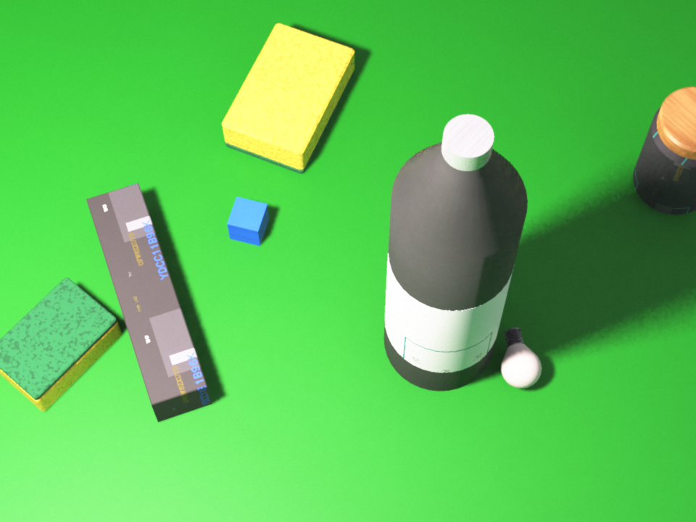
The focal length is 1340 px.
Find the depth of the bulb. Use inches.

Relative to the camera, the bulb sits at a depth of 40.7 inches.

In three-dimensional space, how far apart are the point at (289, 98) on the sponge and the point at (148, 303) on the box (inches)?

Going straight from the point at (289, 98) on the sponge to the point at (148, 303) on the box covers 8.6 inches.

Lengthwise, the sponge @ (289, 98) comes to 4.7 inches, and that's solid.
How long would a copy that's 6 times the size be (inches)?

That comes to 28.2 inches.

